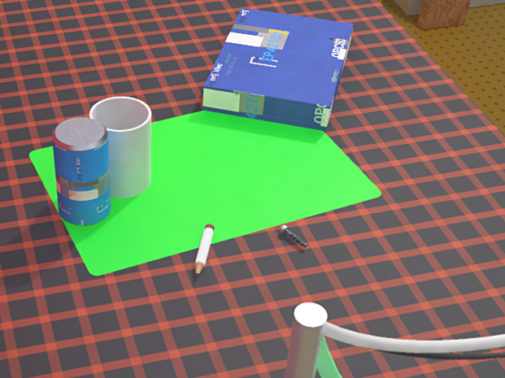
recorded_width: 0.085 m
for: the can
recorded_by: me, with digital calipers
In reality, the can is 0.085 m wide.
